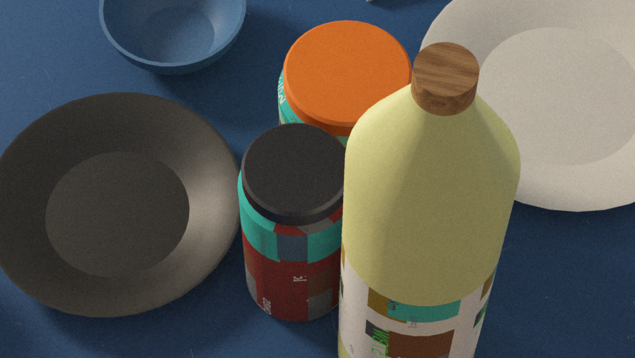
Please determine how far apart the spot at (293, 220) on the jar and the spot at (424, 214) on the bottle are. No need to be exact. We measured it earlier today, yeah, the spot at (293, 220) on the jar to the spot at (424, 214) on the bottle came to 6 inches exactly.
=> 6 inches
